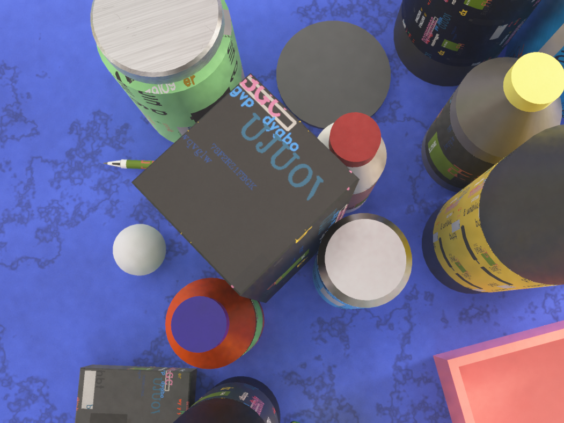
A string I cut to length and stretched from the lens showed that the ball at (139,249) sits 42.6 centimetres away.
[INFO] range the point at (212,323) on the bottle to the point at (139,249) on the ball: 12.9 centimetres
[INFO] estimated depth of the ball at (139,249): 42.6 centimetres
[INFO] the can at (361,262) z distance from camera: 32.4 centimetres
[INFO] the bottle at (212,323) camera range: 32 centimetres
